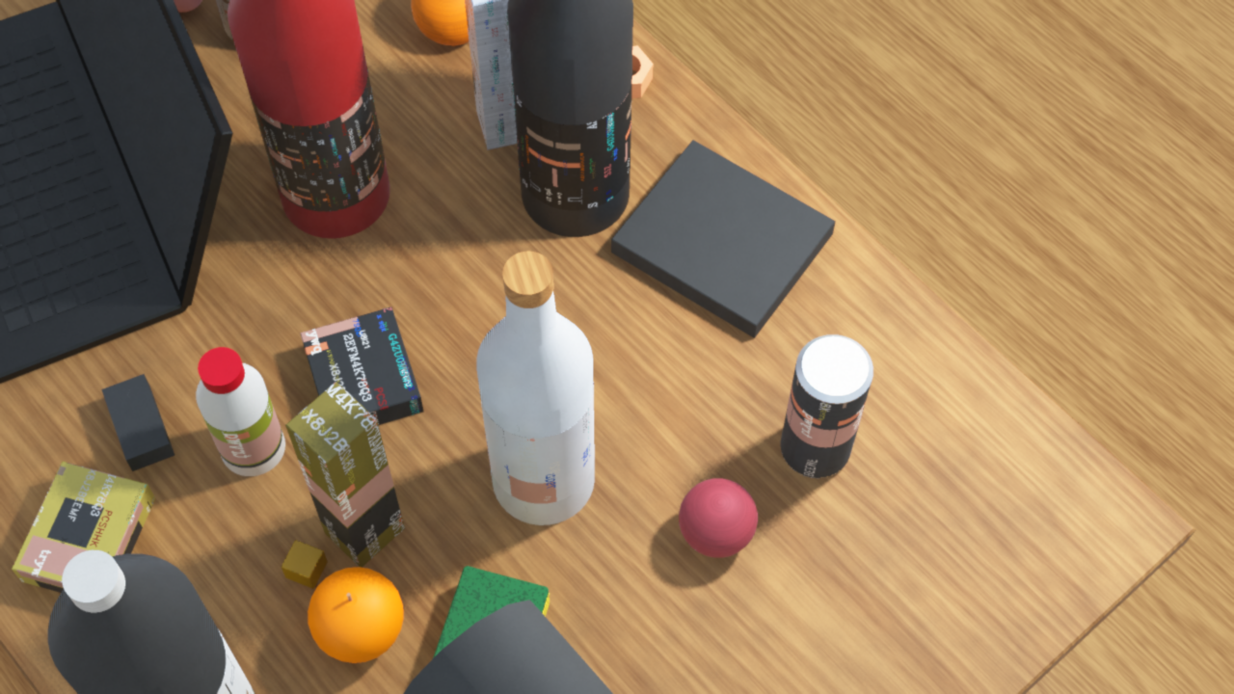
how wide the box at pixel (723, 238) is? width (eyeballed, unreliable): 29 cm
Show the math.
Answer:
Distance: about 141.6 cm
Endpoints: (649, 192), (796, 281)
Apparent size = sqrt((796 - 649)^2 + (281 - 192)^2) = 172 px
Focal length: about 1810 px
Real size = distance * apparent size / focal length = 141.6 * 172 / 1810 = 13.5 cm
